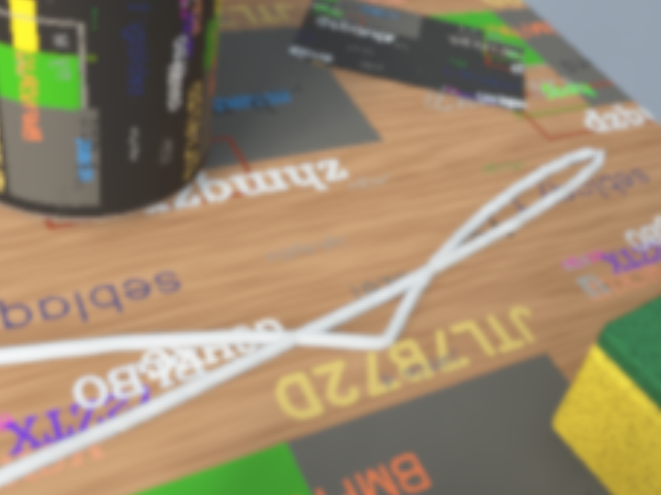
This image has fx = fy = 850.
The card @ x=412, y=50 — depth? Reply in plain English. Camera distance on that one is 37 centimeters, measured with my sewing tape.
The camera is 37 centimeters from the card @ x=412, y=50.
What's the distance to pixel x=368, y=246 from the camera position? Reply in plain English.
It's 27.7 centimeters away.
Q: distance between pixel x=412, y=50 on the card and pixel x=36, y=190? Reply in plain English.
It comes to 18.3 centimeters.
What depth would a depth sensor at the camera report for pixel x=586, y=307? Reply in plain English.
27.2 centimeters.
